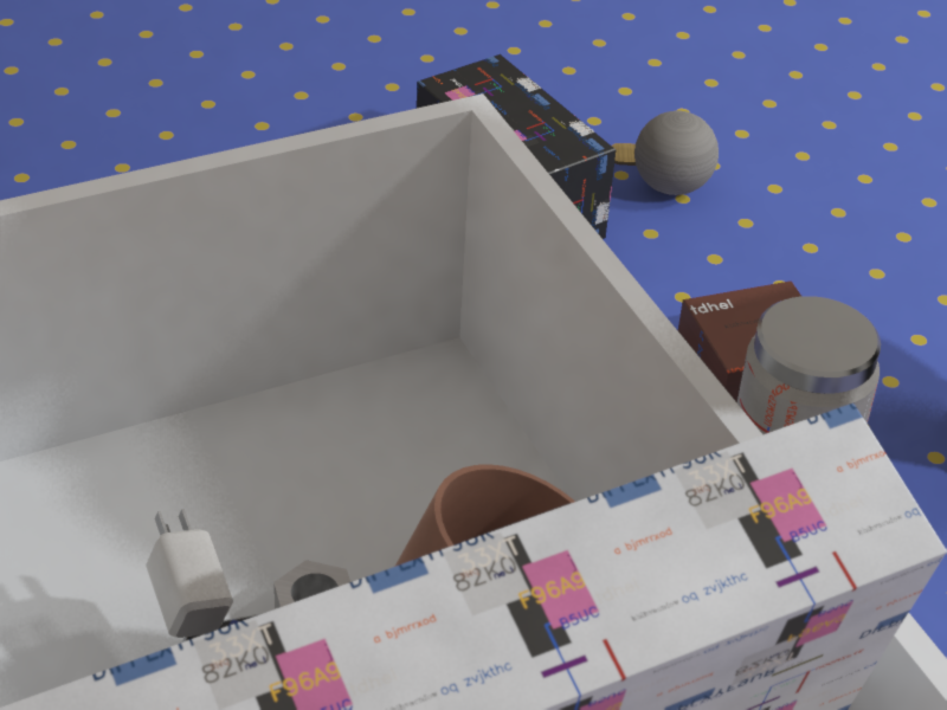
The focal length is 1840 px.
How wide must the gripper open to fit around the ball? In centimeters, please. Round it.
6 centimetres

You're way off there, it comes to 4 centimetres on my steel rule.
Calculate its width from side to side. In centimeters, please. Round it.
4 centimetres

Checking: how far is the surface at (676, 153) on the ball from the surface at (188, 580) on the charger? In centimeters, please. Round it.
36 centimetres

